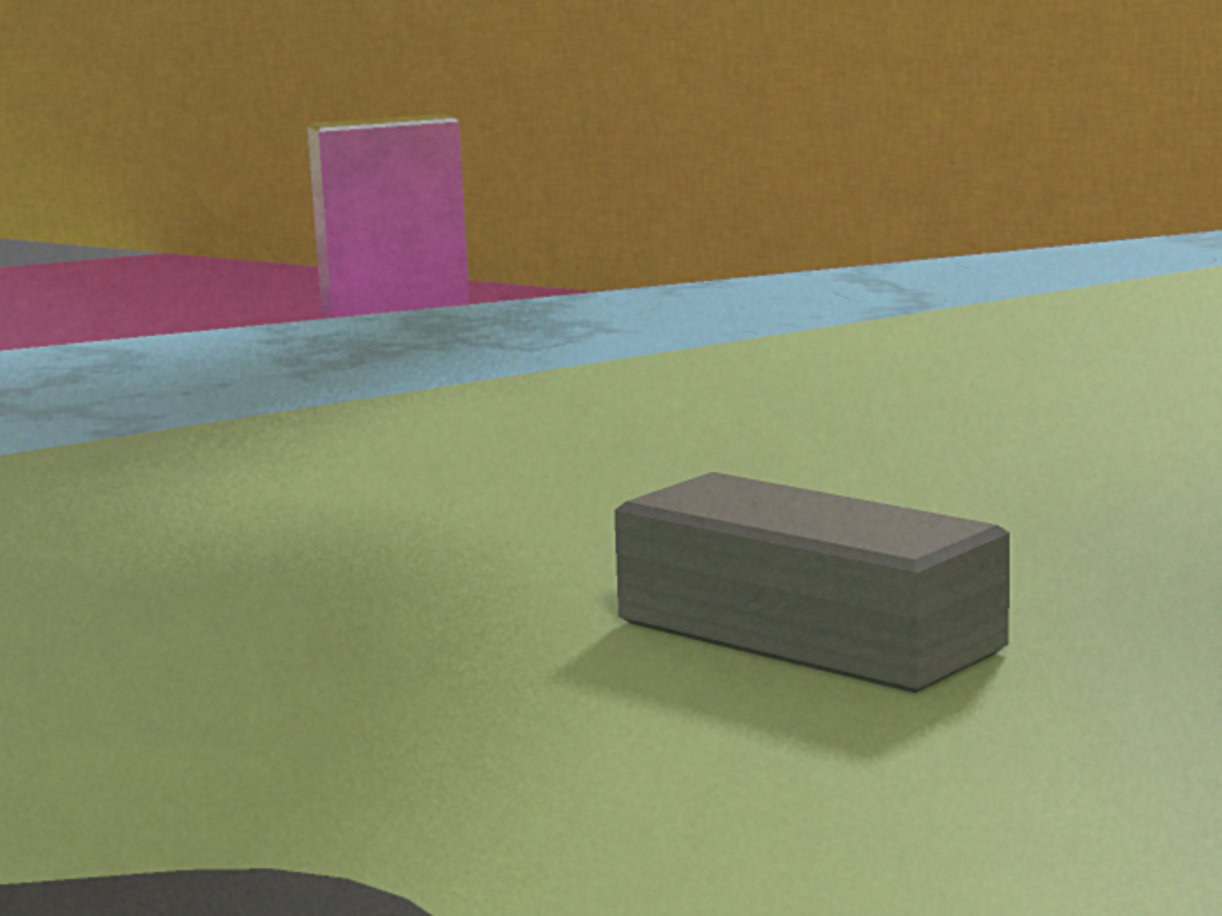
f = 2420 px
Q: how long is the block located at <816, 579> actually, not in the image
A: approx. 49 mm
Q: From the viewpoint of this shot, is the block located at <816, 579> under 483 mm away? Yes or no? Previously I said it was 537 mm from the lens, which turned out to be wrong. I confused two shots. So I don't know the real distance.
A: yes
